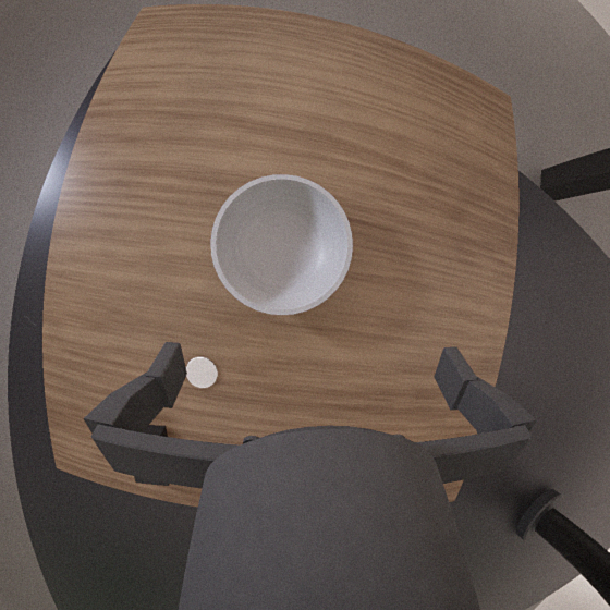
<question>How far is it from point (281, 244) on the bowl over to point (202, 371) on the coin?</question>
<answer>Around 102 mm.</answer>
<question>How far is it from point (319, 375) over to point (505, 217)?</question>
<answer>It's about 219 mm.</answer>
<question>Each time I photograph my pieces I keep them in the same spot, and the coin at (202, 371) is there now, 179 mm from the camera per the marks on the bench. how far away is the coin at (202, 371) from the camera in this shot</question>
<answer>179 mm from the camera.</answer>
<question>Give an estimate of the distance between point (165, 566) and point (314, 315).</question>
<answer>Straight line: 278 mm.</answer>
